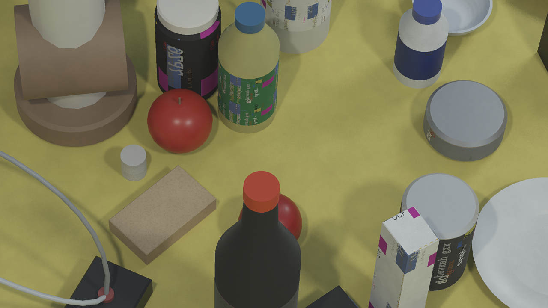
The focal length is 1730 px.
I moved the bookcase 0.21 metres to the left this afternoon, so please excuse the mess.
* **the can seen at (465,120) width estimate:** 0.08 metres
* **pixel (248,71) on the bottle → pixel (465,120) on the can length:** 0.24 metres
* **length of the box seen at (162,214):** 0.1 metres
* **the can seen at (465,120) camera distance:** 1.79 metres
